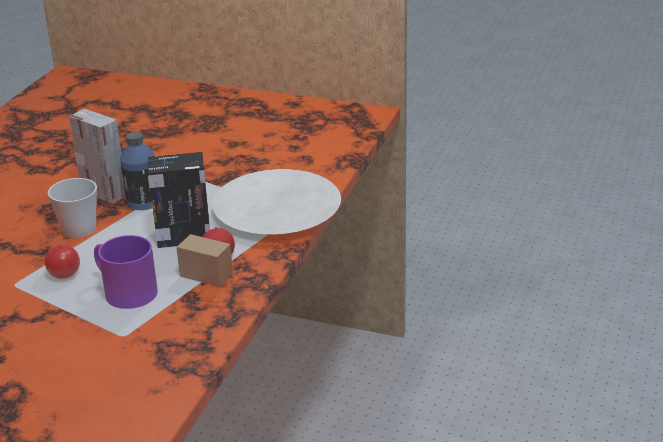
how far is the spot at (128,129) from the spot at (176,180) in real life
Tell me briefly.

Around 0.53 meters, point to point.

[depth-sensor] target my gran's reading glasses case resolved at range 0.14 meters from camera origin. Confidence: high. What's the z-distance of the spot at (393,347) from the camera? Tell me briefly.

I'd estimate 2.85 meters.

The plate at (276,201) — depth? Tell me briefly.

That's 2.2 meters.

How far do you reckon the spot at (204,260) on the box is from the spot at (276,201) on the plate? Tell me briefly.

Close to 0.3 meters.

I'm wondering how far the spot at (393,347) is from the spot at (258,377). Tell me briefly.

Approximately 0.35 meters.

